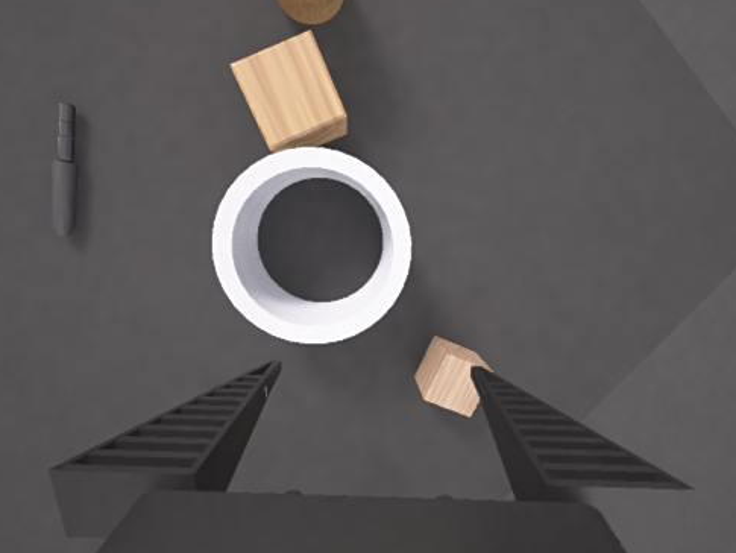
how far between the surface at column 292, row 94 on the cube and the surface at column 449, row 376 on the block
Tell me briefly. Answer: Roughly 6.6 in in a straight line.
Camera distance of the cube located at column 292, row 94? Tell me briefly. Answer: I'd say 6.4 in.
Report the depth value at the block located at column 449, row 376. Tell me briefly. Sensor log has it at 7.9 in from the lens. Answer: From what you told me, 7.9 in.
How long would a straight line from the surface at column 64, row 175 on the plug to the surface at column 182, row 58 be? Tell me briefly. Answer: It comes to 3.5 in.
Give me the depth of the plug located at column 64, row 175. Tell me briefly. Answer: 7.5 in from the camera.
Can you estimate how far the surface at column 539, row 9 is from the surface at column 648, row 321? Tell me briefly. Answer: It comes to 8.3 in.
